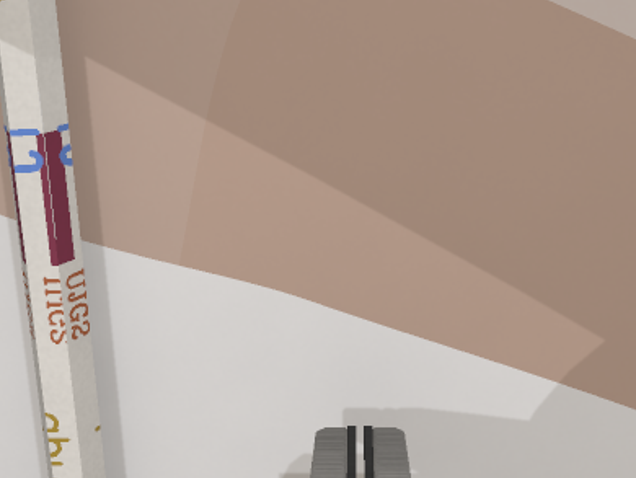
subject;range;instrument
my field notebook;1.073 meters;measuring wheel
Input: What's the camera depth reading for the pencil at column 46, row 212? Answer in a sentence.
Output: The distance between the lens and the pencil at column 46, row 212 is 0.126 meters.
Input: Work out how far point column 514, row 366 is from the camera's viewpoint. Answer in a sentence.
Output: The camera sees point column 514, row 366 at a depth of 0.139 meters.
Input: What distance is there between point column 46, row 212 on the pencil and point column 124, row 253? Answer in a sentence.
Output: Measured point to point, point column 46, row 212 on the pencil and point column 124, row 253 are 0.014 meters apart.
